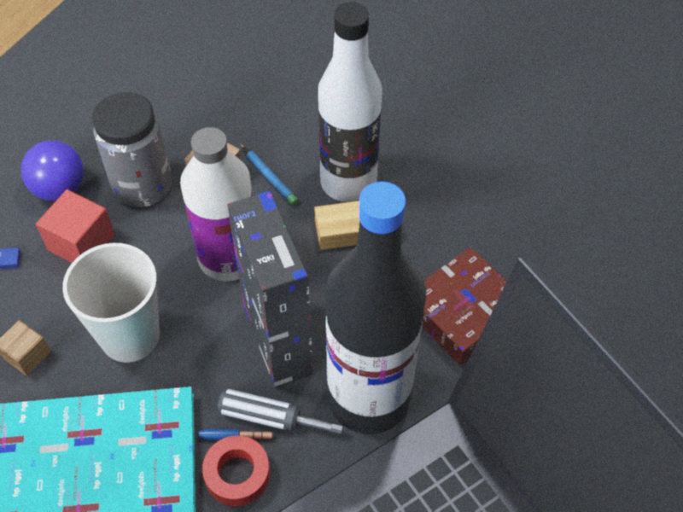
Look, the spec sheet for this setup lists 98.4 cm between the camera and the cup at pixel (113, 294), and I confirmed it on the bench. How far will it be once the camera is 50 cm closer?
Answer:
48.4 cm
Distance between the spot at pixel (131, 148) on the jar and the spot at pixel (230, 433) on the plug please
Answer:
31.4 cm
